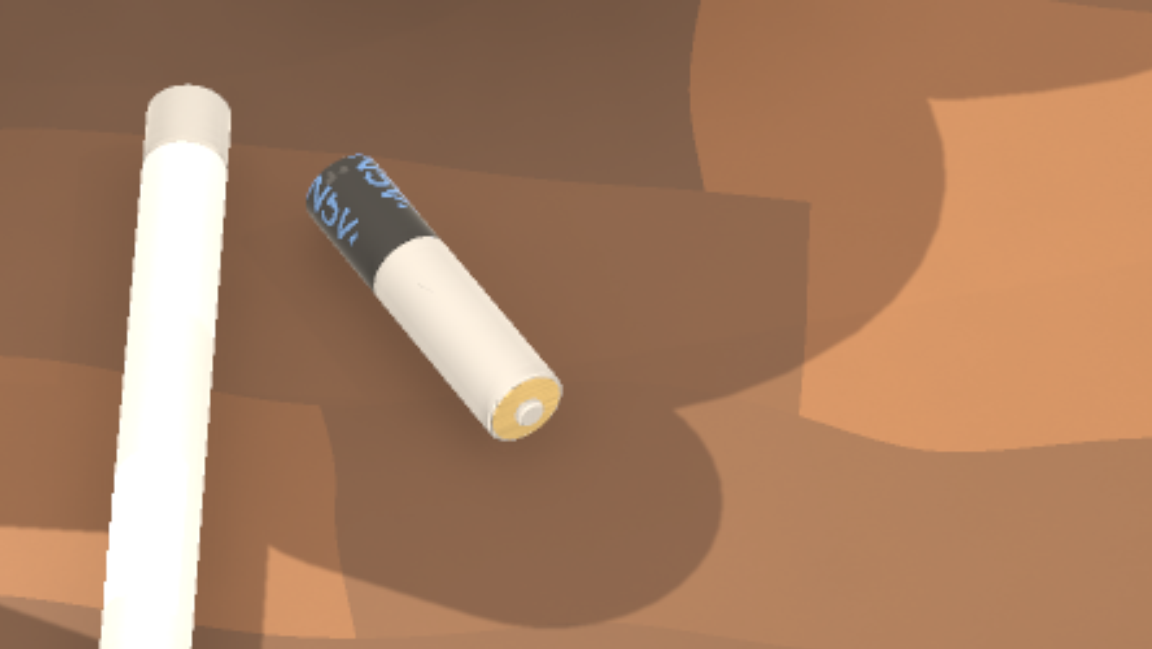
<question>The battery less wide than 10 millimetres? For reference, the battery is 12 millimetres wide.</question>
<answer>No</answer>
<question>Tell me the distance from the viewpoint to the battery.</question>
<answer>That's 917 millimetres.</answer>
